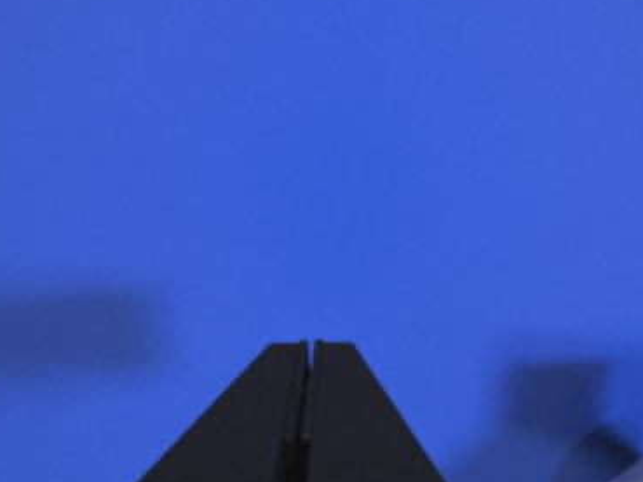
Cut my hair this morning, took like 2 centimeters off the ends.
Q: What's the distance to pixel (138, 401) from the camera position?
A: The camera is separated from pixel (138, 401) by 15.2 centimeters.
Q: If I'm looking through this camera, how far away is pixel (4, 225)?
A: The camera is separated from pixel (4, 225) by 14.1 centimeters.
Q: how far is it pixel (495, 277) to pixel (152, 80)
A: In the real scene, pixel (495, 277) and pixel (152, 80) are separated by 6.8 centimeters, point to point.
